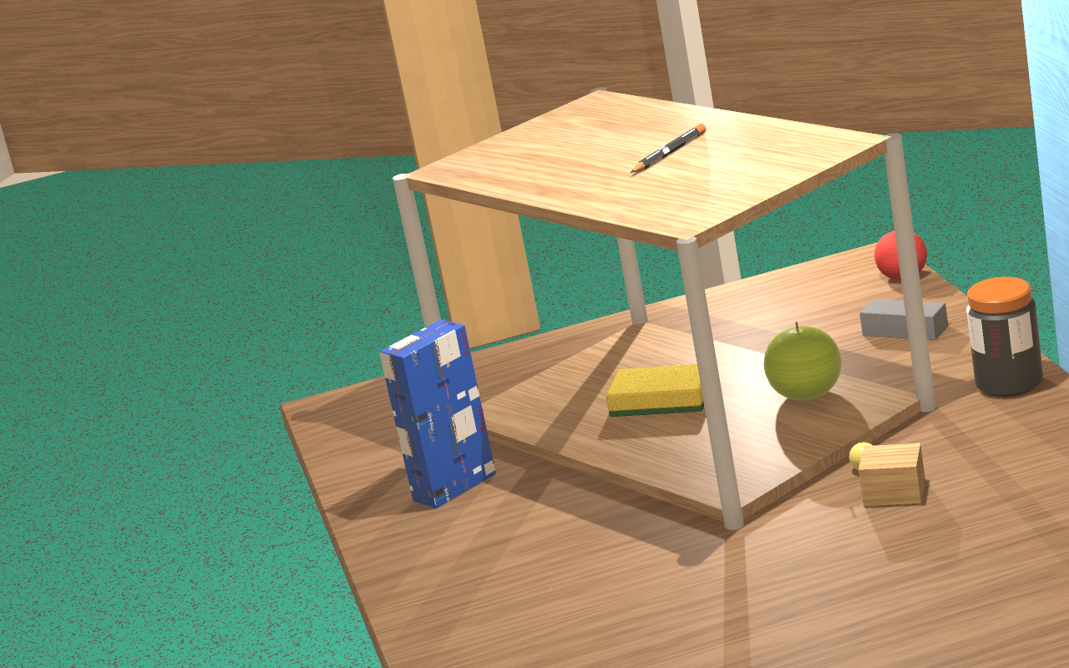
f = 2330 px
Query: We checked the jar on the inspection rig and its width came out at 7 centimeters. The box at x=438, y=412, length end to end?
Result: 18 centimeters
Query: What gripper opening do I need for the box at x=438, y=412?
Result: 10 centimeters
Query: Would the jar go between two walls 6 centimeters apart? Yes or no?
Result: no
